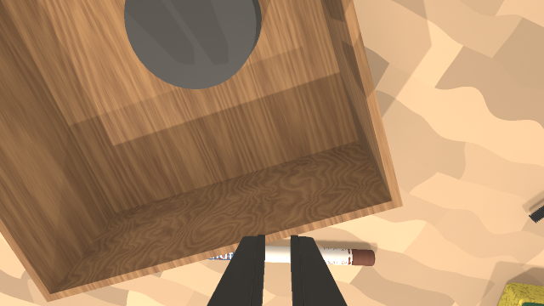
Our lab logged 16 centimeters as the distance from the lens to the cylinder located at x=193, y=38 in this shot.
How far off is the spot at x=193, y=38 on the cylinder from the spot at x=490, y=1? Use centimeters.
The 3D distance between the spot at x=193, y=38 on the cylinder and the spot at x=490, y=1 comes to 15 centimeters.
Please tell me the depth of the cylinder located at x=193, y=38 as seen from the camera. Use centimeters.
The cylinder located at x=193, y=38 has a depth from the camera of 16 centimeters.
